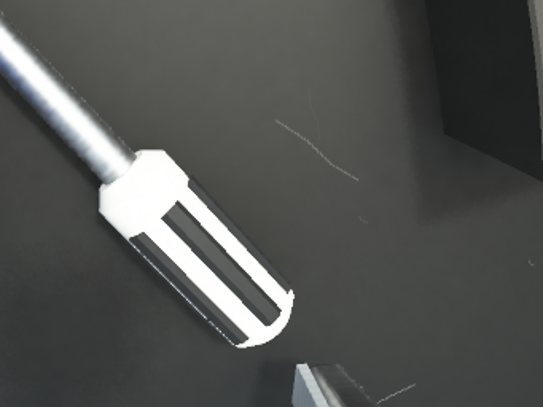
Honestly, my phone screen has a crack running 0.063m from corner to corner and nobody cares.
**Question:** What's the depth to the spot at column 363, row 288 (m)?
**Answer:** 0.146m

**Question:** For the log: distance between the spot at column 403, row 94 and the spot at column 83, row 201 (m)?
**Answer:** 0.074m

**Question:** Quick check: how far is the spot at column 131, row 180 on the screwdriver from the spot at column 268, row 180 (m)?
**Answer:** 0.034m

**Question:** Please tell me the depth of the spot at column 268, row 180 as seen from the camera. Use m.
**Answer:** 0.132m

